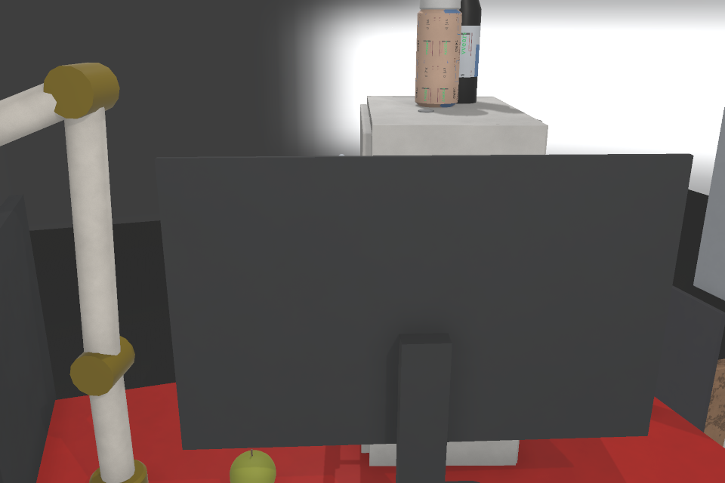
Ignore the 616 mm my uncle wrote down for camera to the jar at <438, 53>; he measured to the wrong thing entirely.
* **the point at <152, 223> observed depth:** 5303 mm
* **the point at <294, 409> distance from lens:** 764 mm
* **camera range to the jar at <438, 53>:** 945 mm
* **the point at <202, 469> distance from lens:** 951 mm
